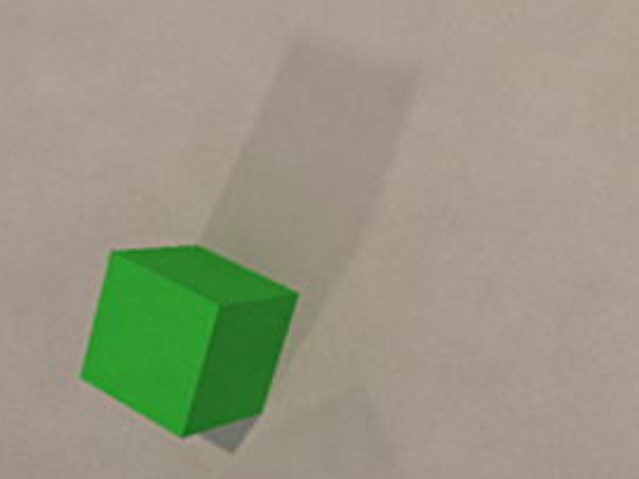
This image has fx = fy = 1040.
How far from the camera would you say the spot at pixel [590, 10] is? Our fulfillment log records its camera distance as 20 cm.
20 cm
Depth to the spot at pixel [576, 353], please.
20.3 cm
